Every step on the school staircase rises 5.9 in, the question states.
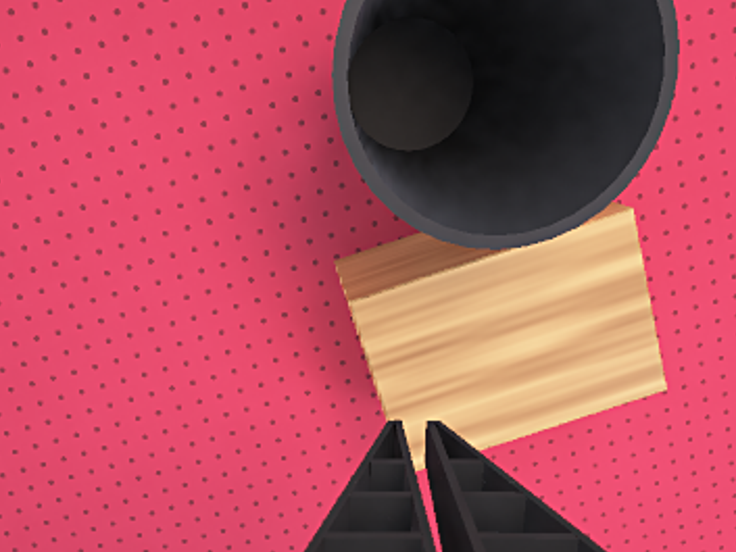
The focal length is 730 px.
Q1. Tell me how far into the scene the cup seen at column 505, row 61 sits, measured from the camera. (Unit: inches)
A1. 8.8 in

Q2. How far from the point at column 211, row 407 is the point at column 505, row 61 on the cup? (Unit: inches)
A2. 6.3 in

